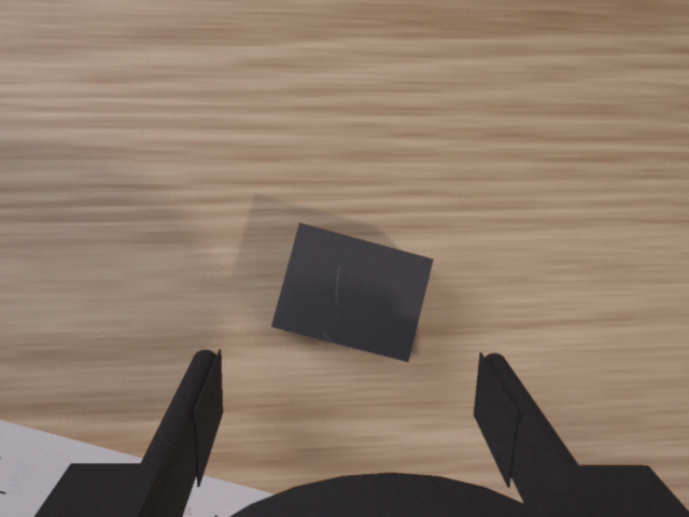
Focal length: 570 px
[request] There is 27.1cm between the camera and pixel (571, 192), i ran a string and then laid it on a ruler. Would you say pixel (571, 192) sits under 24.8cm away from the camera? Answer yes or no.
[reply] No
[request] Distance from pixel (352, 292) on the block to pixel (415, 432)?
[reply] 7.6cm
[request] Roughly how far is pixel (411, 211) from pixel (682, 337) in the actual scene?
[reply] It comes to 14.2cm.
